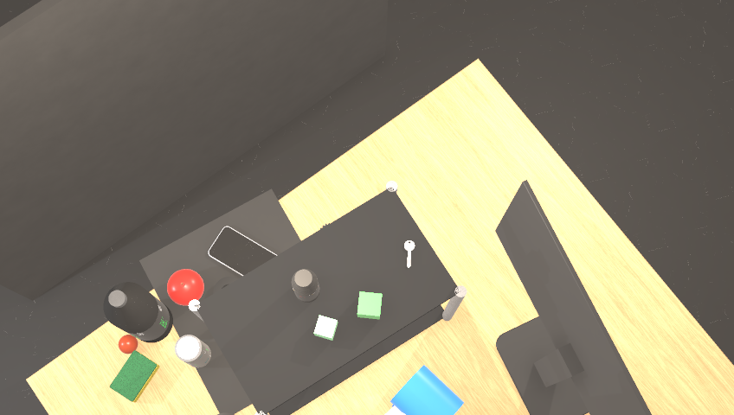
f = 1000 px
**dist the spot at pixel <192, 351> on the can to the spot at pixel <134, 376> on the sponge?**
0.17 m

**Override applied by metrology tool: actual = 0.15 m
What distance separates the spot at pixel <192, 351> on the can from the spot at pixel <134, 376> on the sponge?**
0.15 m

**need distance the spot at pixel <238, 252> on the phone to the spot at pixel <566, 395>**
0.64 m

